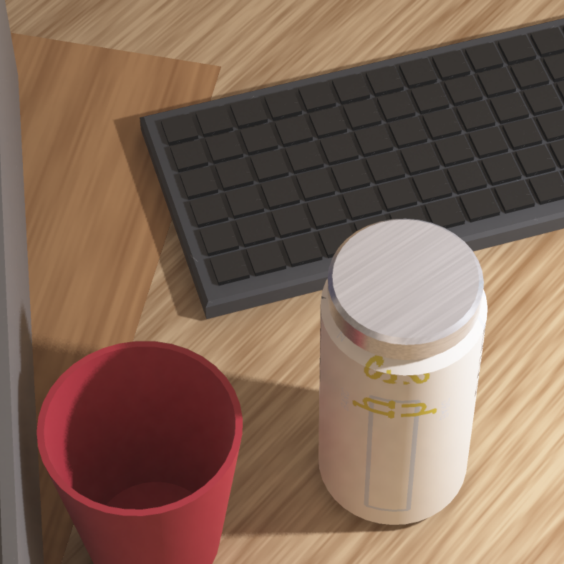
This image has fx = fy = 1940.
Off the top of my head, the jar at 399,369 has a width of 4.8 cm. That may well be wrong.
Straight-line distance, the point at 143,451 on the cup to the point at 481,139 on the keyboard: 25.7 cm.
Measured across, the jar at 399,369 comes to 6.7 cm.
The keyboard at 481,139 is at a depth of 101.6 cm.
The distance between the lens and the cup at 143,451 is 89.3 cm.
